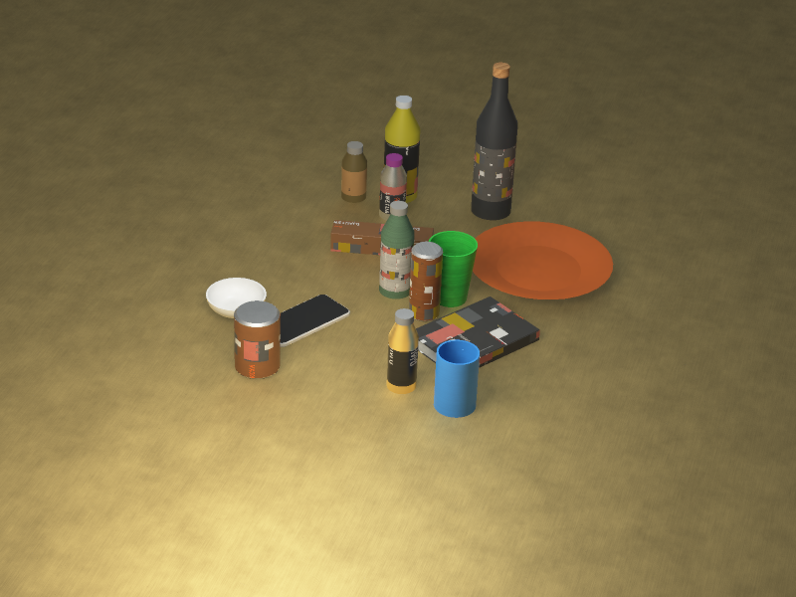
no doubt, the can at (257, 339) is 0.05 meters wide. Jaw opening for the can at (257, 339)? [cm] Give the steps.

True span ≈ 5.0 cm (given)
No estimate is needed, so the answer is 5.0 cm.
